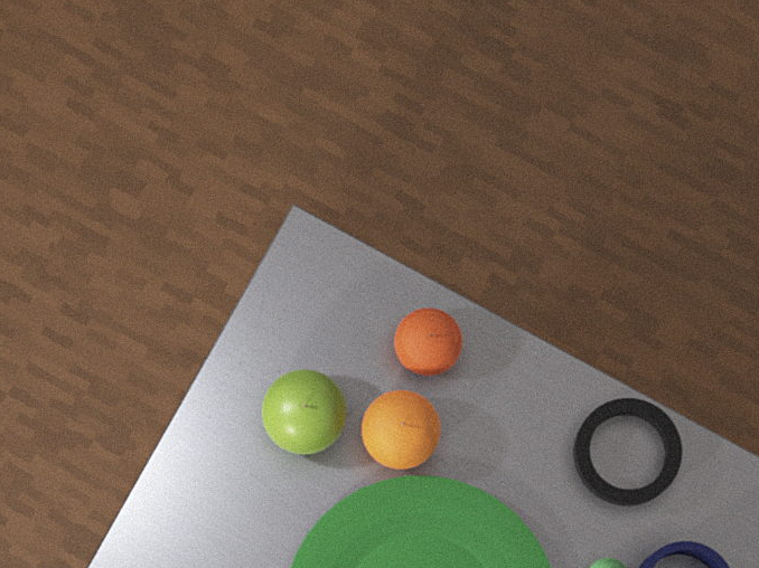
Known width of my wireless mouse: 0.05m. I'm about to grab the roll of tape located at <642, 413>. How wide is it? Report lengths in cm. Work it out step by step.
Distance ~ 274.8 cm
Edges: (589, 490), (665, 414)
Size in the image = sqrt((665 - 589)**2 + (490 - 414)**2) = 107 px
Focal length ~ 2840 px
Real size = distance * size in the image / focal length = 274.8 * 107 / 2840 = 10.4 cm
